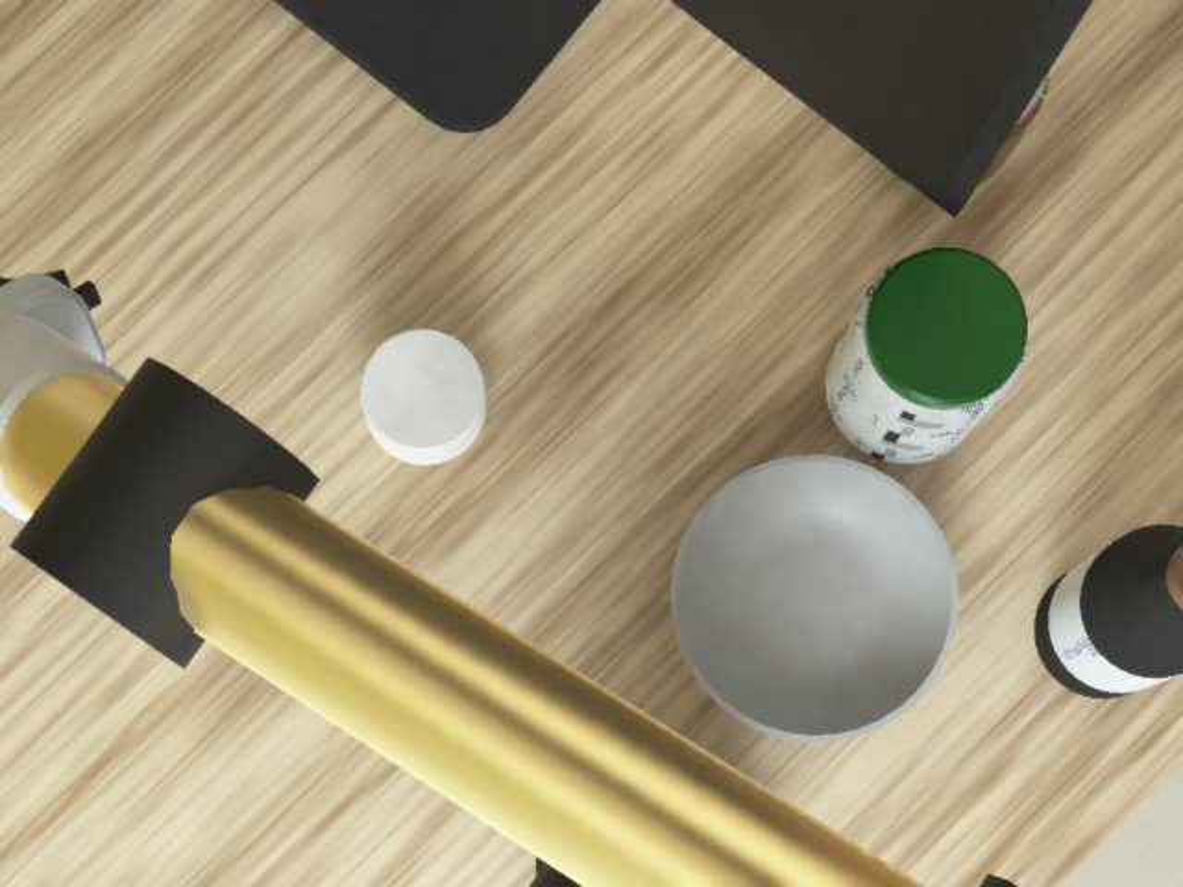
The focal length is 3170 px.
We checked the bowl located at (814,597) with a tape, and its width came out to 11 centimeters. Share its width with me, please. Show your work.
True size ≈ 11.0 cm, as given
Answer: 11.0 cm
